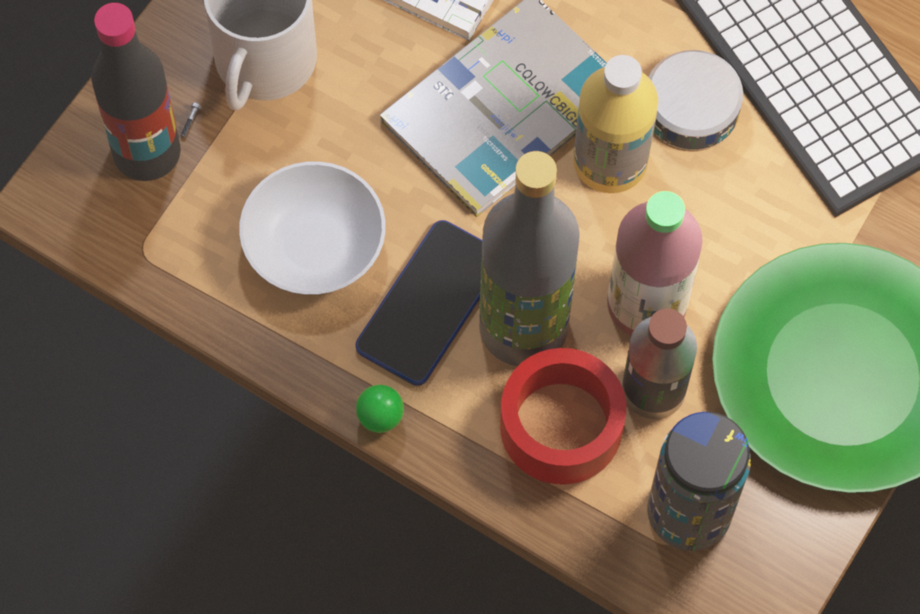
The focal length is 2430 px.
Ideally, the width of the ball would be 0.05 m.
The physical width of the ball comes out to 0.04 m.
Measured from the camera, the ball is 2 m away.
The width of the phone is 0.07 m.
